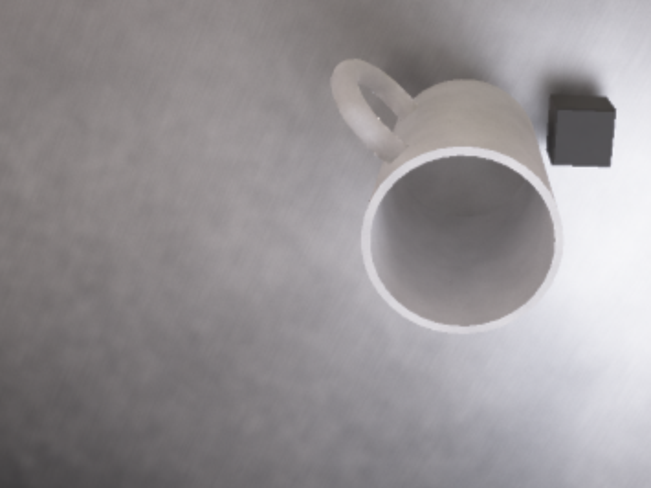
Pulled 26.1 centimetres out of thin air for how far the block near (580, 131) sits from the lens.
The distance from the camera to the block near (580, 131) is 33.4 centimetres.
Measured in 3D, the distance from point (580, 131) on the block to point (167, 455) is 28.7 centimetres.
